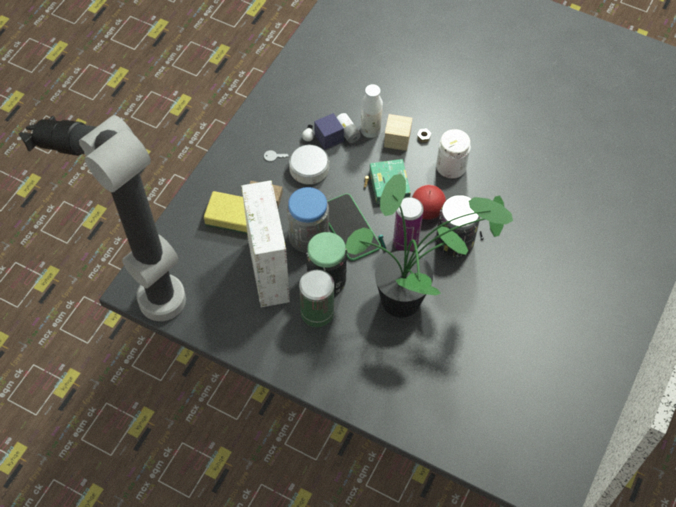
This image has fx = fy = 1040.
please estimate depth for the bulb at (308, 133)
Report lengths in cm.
227
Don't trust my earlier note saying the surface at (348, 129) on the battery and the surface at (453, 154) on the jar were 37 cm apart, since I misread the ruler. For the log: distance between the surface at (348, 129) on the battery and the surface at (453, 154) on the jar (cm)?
25
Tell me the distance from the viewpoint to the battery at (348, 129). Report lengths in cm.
227
